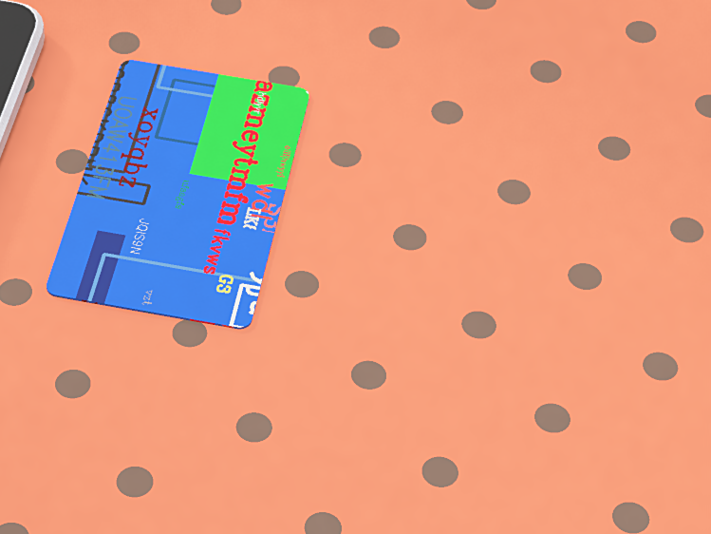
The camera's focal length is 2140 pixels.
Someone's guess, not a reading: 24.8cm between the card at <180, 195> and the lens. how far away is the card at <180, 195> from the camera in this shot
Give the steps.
True span ≈ 5.4 cm
Endpoints: (86, 168), (277, 217)
Span in pixels = √((277 − 86)² + (217 − 168)²) = 197 px
Depth = focal length × true span ÷ span in pixels = 2140 × 5.4 ÷ 197 = 58.7 cm
